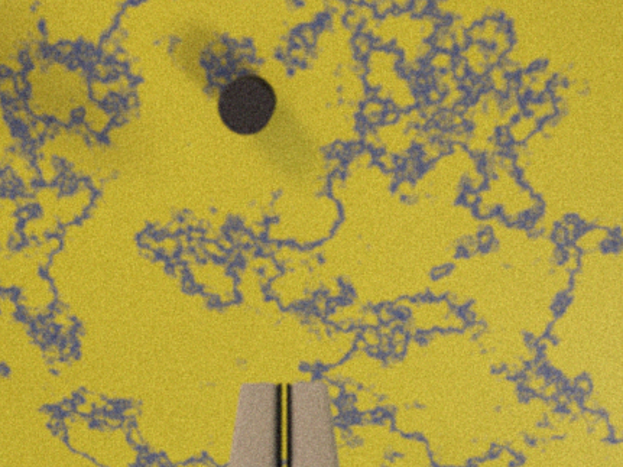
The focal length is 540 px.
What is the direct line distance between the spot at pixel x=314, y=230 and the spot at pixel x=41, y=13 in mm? ~104 mm
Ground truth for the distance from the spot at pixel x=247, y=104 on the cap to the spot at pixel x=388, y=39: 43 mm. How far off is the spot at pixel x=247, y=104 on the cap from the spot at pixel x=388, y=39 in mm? 43 mm
